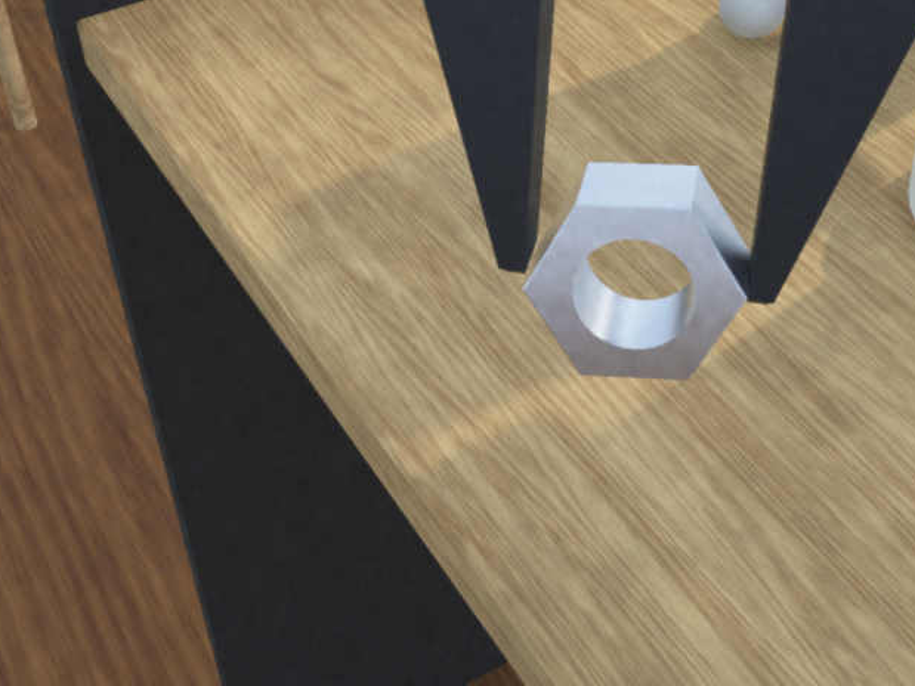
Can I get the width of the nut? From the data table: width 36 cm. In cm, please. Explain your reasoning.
36 cm can't be right, so I'll go by the picture.
Depth: about 25.1 cm
Edge pixels: (530, 265), (747, 276)
Size in pixels = sqrt((747 - 530)^2 + (276 - 265)^2) = 217 px
Focal length: about 1530 px
Actual size = depth * size in pixels / focal length = 25.1 * 217 / 1530 = 3.6 cm
